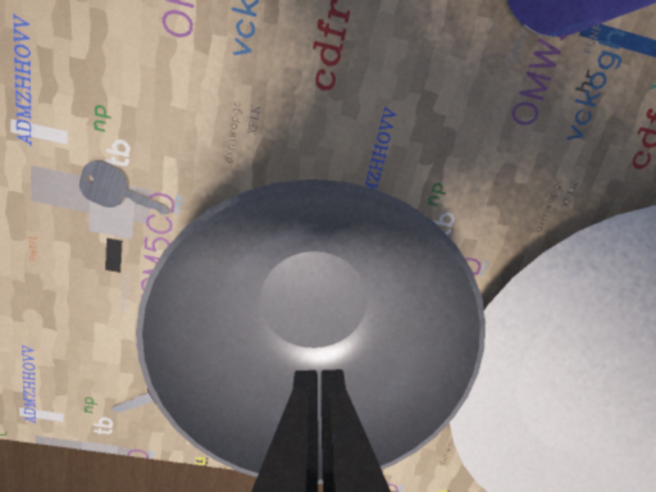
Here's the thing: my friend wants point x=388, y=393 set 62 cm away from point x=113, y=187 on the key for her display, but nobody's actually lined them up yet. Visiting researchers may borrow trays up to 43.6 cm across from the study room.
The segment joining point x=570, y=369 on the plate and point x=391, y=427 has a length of 14.5 cm.
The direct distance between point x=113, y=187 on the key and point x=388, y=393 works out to 21.1 cm.
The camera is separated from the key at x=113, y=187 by 21 cm.
